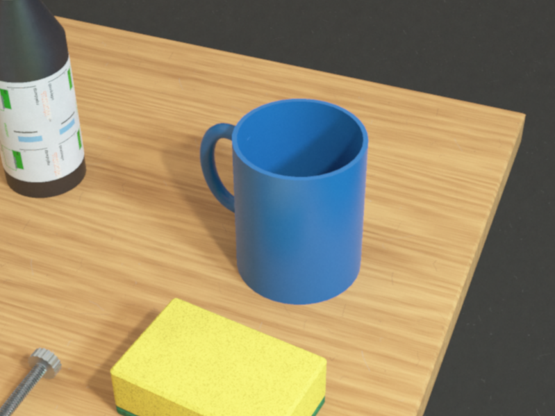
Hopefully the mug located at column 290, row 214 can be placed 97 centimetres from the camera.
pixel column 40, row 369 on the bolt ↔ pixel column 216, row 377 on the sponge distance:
11.2 centimetres
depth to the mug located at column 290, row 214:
63.7 centimetres
